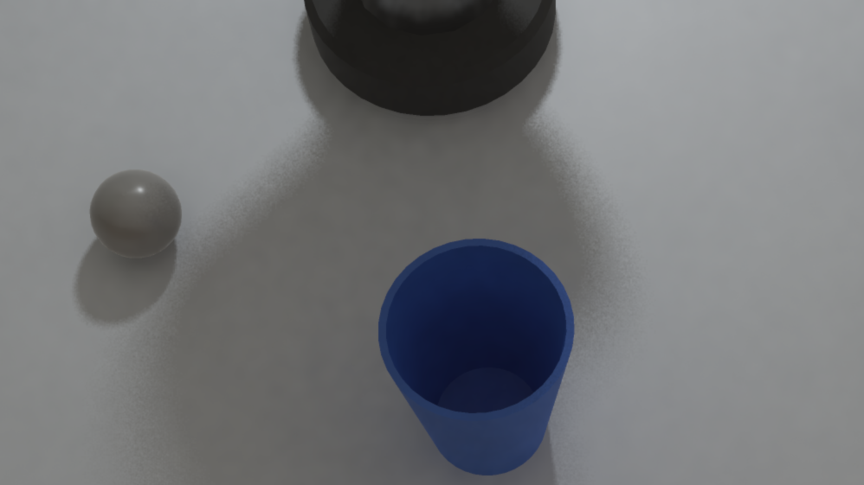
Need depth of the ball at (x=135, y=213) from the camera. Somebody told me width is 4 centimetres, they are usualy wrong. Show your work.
Real size ≈ 3.9 cm
Edges: (90, 213), (181, 213)
Apparent size = 181 - 90 = 91 px
Focal length ≈ 1550 px
Depth = focal length · real size / apparent size = 1550 · 3.9 / 91 = 66.4 cm
